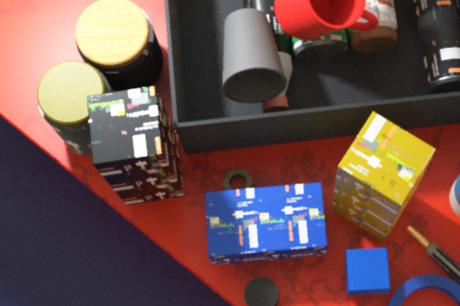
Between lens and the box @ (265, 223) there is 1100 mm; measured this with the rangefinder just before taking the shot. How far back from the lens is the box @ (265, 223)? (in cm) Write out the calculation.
Depth = 110.0 cm (given)
Answer: 110.0 cm
